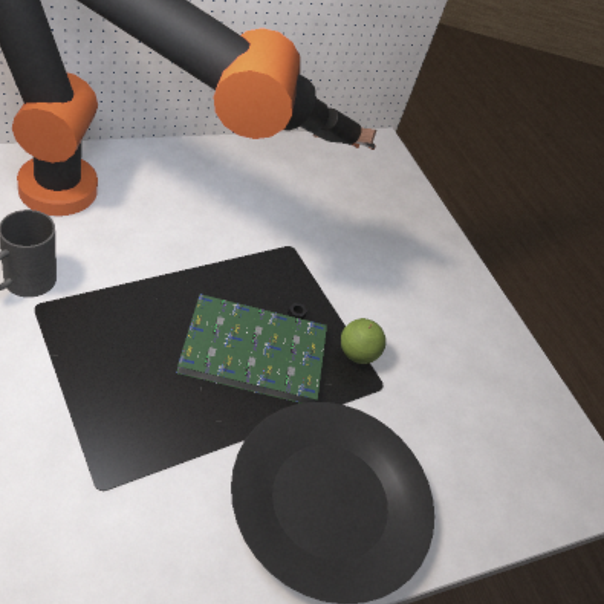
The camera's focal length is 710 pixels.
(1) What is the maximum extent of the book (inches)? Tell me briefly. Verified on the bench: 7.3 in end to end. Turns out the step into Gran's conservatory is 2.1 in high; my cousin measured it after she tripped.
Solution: That's given as 7.3 in.
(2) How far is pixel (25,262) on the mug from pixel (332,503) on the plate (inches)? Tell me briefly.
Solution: 19.5 in
